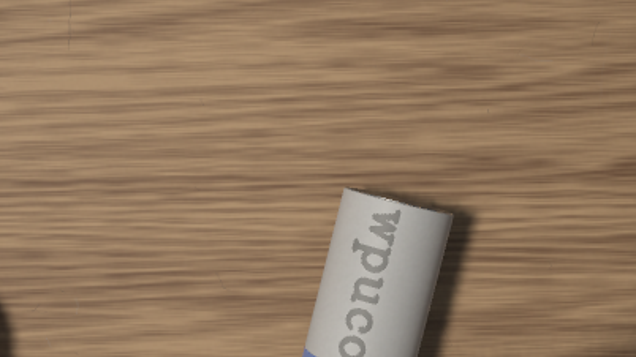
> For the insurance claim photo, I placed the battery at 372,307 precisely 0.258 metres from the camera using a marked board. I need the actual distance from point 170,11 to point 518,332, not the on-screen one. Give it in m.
I get 0.15 metres.
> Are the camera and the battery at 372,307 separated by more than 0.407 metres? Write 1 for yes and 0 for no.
0
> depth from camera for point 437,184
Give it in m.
0.29 metres.
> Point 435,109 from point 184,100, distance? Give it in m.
Straight line: 0.079 metres.
